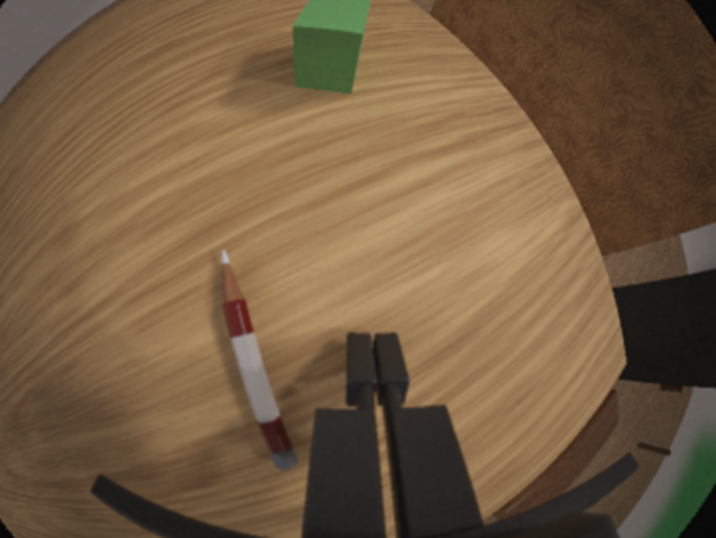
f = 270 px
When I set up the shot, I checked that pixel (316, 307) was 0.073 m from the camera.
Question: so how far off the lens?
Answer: 0.073 m.

